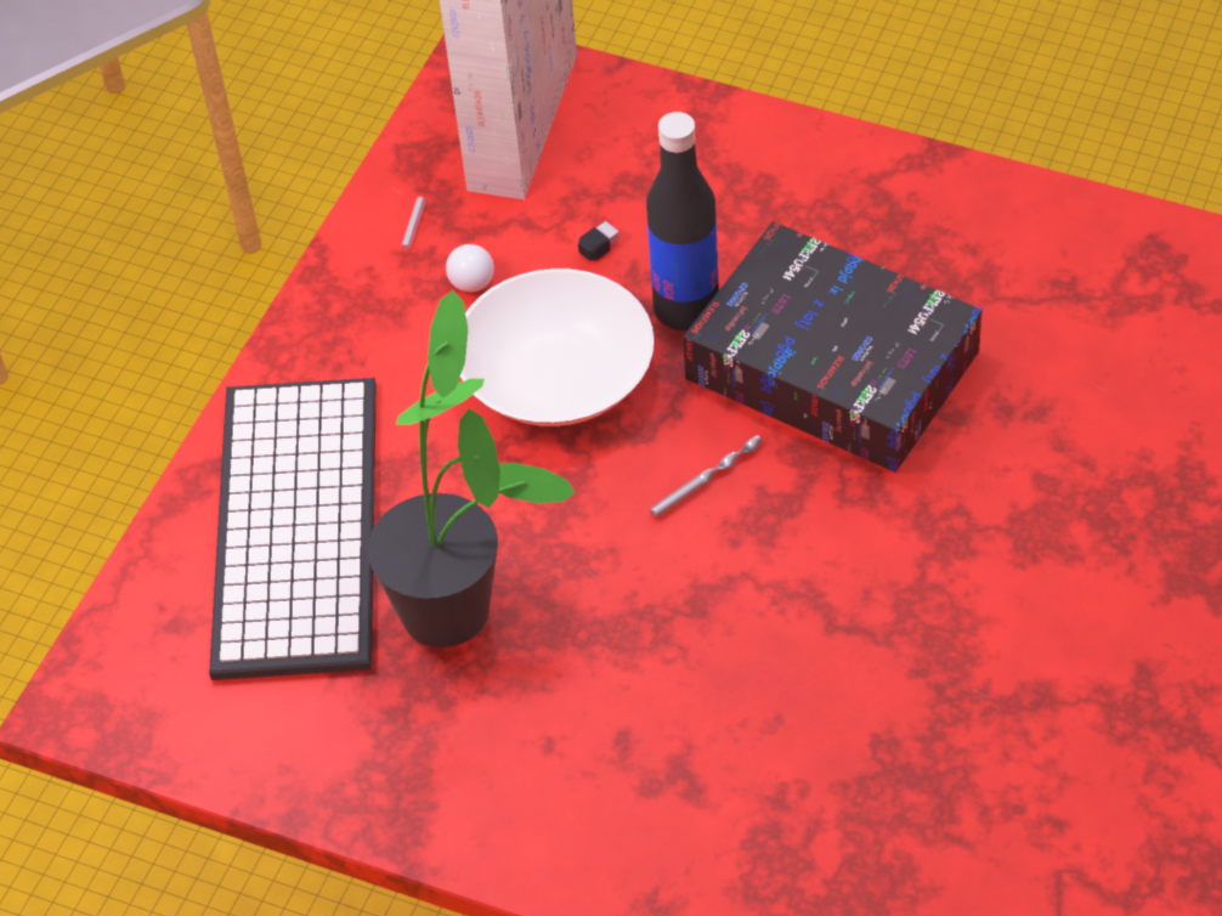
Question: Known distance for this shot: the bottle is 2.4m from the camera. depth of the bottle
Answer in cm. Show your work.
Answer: Depth ≈ 240.0 cm, as given
There's nothing to calculate: the depth is 240.0 cm.
